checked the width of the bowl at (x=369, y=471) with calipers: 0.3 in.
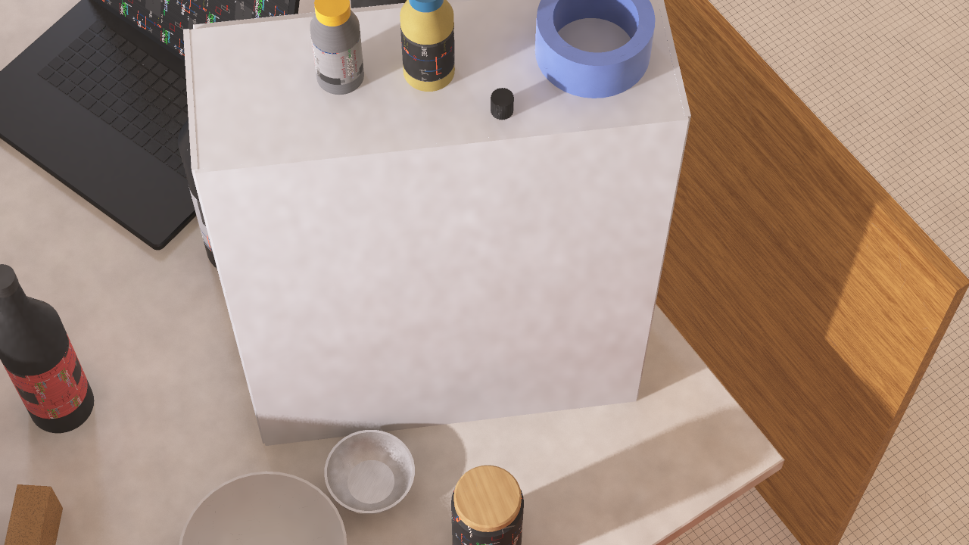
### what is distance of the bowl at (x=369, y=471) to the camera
6.5ft

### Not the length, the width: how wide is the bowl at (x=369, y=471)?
About 0.3ft, going by the photo. Is 0.3 in a typo?

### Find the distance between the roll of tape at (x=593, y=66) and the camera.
4.9ft

